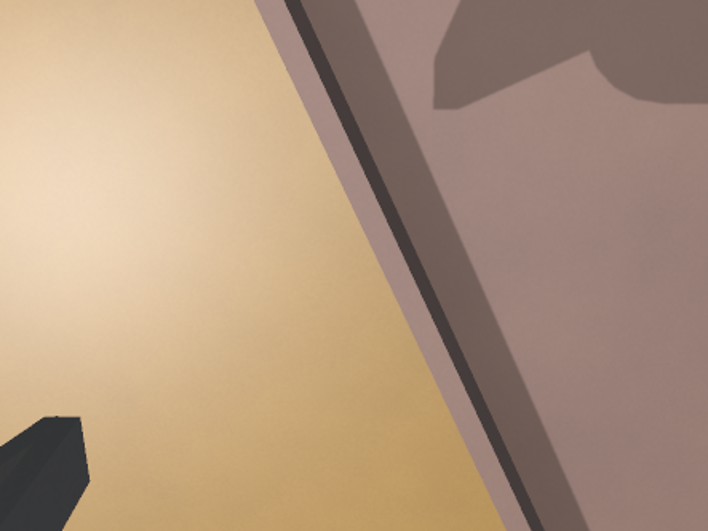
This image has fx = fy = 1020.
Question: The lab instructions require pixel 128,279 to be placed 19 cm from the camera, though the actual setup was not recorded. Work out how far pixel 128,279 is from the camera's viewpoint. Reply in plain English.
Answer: I'd estimate 22.1 cm.

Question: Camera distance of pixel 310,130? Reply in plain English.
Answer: I'd estimate 20.8 cm.

